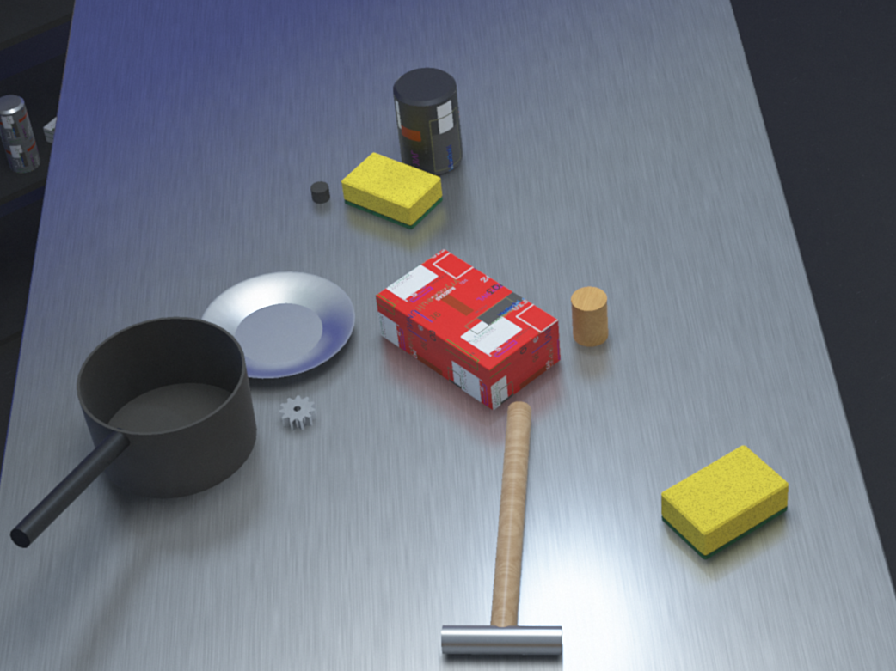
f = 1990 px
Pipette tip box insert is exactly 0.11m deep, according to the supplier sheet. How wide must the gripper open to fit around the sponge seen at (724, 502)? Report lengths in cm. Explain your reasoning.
Distance ~ 191.5 cm
Edge pixels: (704, 467), (745, 535)
Apparent size = sqrt((745 - 704)**2 + (535 - 467)**2) = 79 px
Actual size = distance * apparent size / focal length = 191.5 * 79 / 1990 = 7.6 cm
